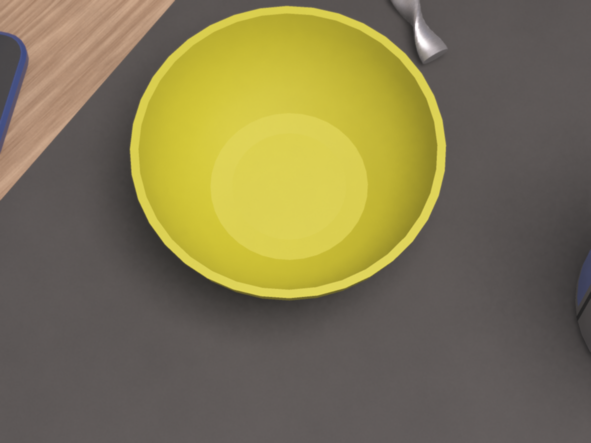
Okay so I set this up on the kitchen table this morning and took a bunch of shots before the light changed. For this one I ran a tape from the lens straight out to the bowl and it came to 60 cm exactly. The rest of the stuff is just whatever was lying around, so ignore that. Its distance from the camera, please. It's 60 cm, as stated.
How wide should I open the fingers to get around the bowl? 11.2 cm wide.
